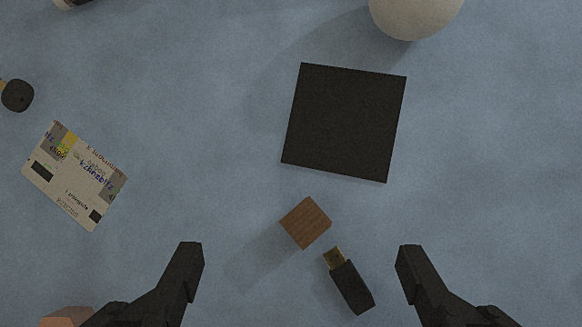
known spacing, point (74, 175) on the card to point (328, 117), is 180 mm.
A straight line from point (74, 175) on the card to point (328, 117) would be 180 mm long.
